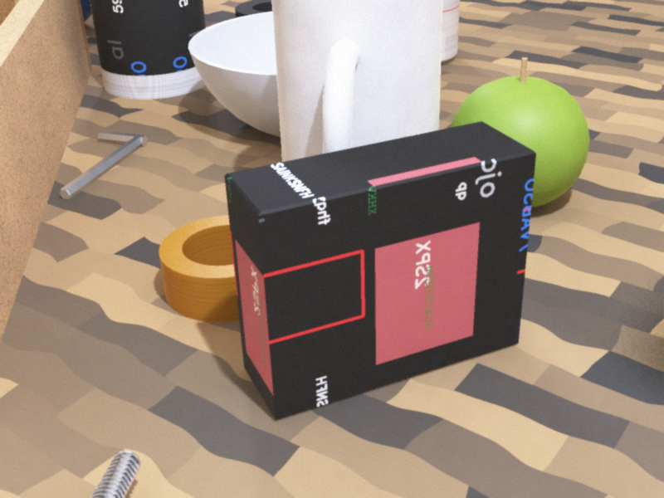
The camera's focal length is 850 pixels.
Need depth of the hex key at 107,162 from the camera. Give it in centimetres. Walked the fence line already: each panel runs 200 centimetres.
I'd say 43.2 cm.
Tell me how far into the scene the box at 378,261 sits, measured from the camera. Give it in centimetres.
25.1 cm from the camera.
